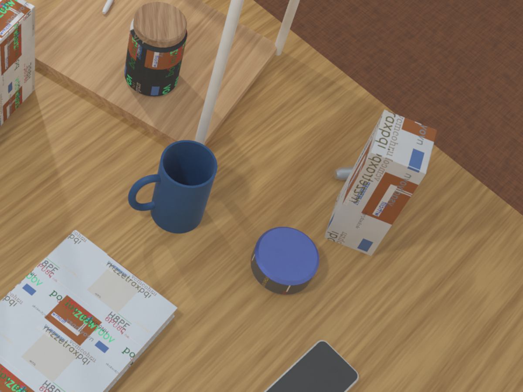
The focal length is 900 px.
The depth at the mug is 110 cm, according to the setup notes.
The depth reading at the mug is 110 cm.
